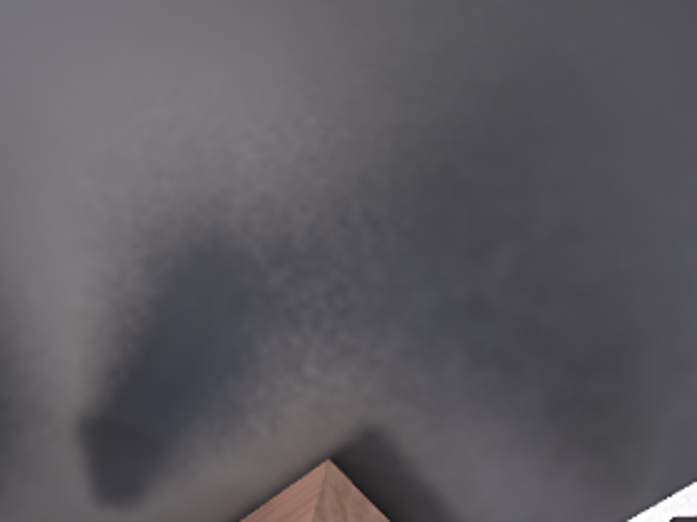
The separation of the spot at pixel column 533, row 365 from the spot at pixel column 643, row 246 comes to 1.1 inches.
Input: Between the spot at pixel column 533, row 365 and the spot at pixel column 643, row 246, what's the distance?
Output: From what you told me, 1.1 inches.
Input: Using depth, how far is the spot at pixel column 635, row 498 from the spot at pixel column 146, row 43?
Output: 4.7 inches
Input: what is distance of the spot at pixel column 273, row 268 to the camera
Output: That's 4.1 inches.
